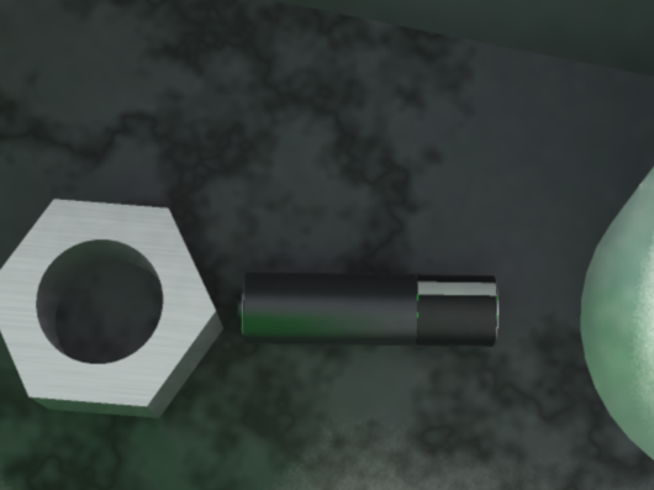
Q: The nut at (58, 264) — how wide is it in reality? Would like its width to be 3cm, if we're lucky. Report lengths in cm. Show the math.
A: Distance from the camera ≈ 28.7 cm
Endpoints: (10, 352), (195, 268)
Span in the image = √((195 − 10)² + (352 − 268)²) = 203 px
Focal length ≈ 1510 px
True span = distance from the camera × span in the image / focal length = 28.7 × 203 / 1510 = 3.9 cm
